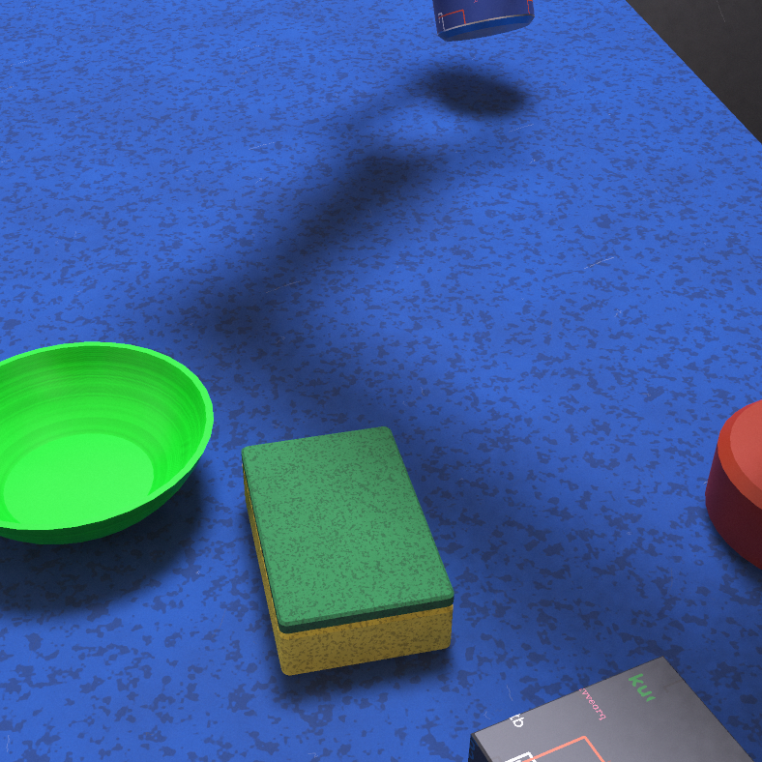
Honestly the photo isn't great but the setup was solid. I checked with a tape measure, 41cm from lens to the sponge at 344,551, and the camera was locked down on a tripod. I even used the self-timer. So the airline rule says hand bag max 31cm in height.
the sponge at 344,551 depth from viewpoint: 41cm
